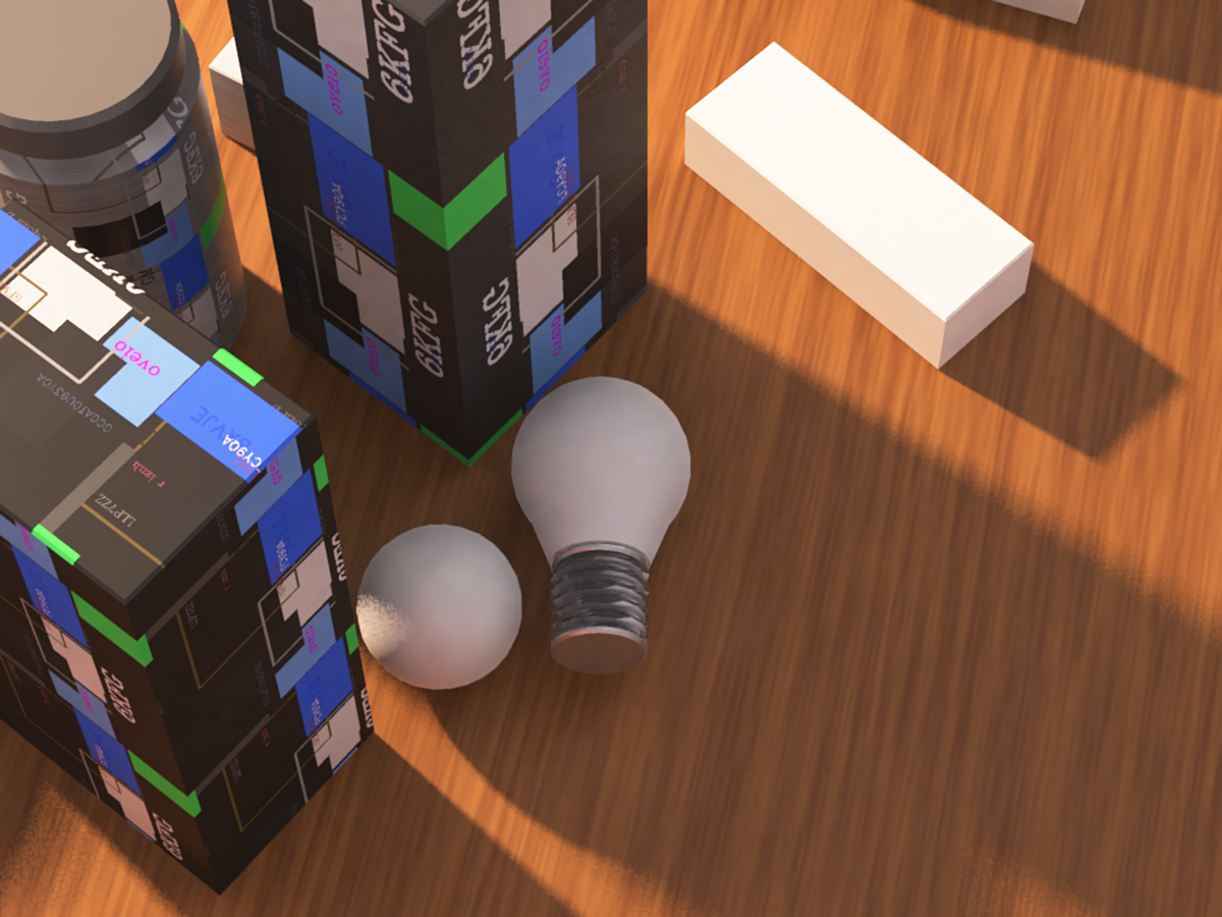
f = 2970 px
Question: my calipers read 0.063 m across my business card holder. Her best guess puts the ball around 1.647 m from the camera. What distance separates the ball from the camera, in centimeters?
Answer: 74.9

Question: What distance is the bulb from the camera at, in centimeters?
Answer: 76.4

